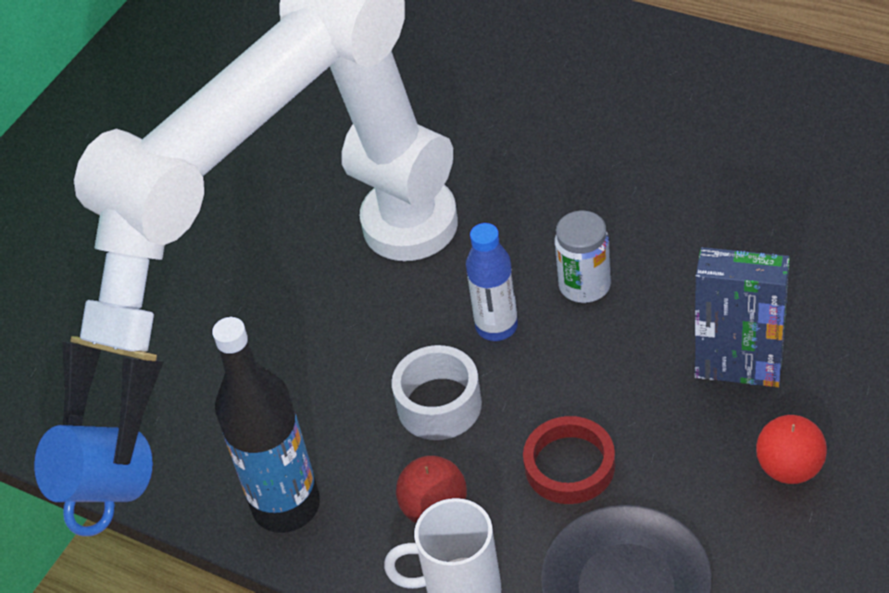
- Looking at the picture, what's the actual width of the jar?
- I'd put it at 0.06 m.
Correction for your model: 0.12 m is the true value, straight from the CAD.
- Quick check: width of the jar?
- That's given as 0.12 m.
